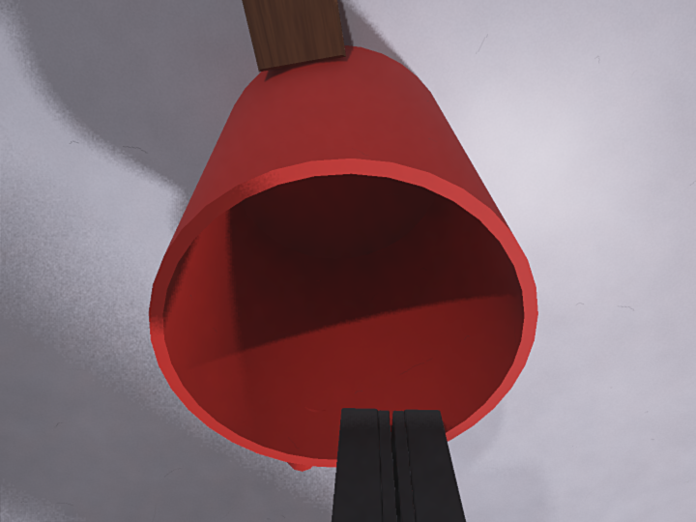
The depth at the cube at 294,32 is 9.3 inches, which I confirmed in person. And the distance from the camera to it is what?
9.3 inches.
